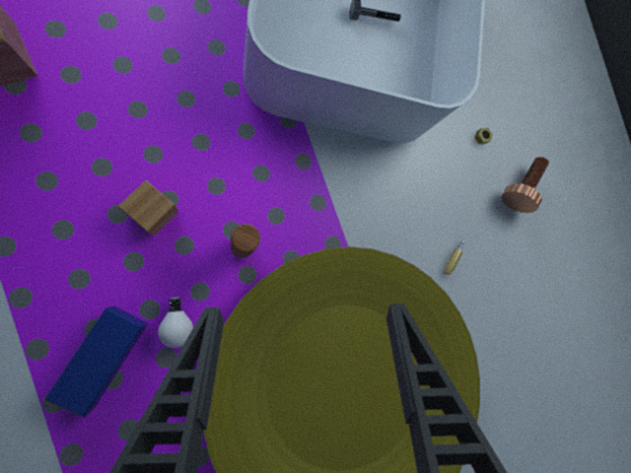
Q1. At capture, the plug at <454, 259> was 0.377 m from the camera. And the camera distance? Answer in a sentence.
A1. The camera is 0.377 m from the plug at <454, 259>.

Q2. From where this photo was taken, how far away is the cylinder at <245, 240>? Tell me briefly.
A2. Depth: 0.275 m.

